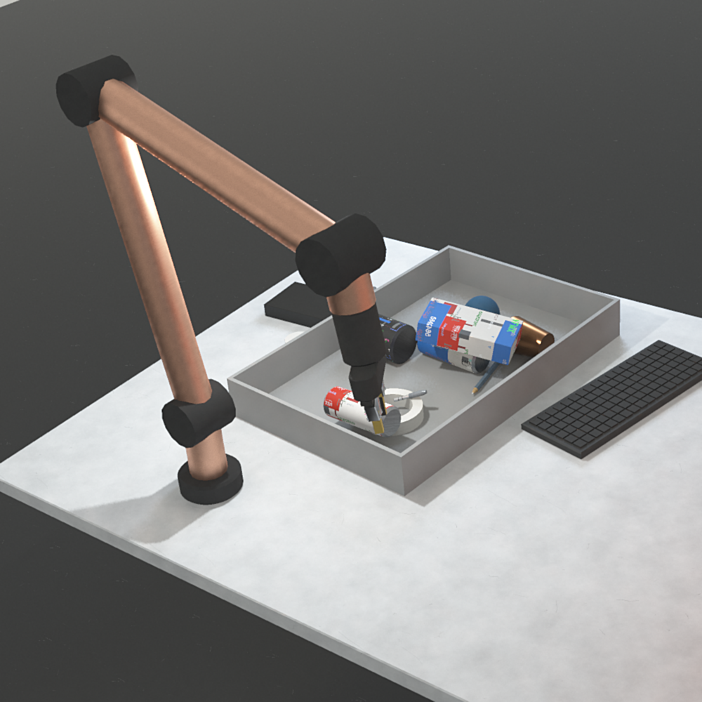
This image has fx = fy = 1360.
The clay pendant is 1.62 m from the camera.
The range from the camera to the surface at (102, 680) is 2.72 m.
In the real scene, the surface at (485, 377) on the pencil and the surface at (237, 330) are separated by 0.53 m, point to point.
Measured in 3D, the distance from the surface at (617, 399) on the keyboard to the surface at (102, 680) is 1.19 m.
